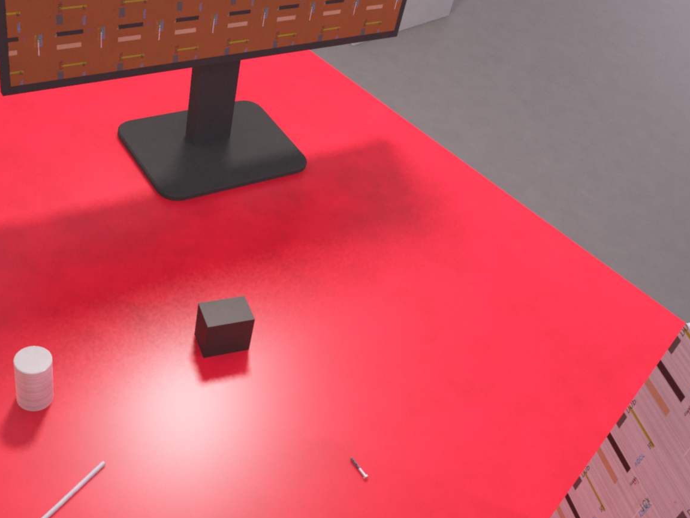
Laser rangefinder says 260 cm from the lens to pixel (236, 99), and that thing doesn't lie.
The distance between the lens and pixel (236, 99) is 260 cm.
